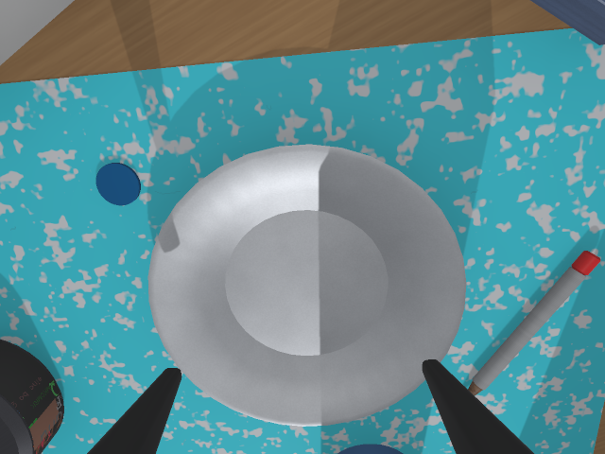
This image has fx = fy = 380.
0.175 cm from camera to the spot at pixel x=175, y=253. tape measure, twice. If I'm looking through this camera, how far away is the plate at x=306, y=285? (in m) 0.193 metres
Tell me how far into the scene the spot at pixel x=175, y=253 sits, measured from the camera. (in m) 0.175 cm can't be right. It looks like about 0.175 metres.
